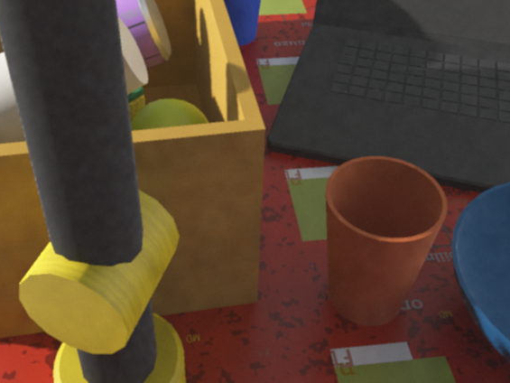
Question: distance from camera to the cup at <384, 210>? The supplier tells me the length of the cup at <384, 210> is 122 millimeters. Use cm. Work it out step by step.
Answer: Actual span = 12.2 cm, as given
Edges: (386, 157), (386, 322)
Span in the image = 322 - 157 = 165 px
Focal length ≈ 670 px
Depth = focal length × actual span / span in the image = 670 × 12.2 / 165 = 49.5 cm
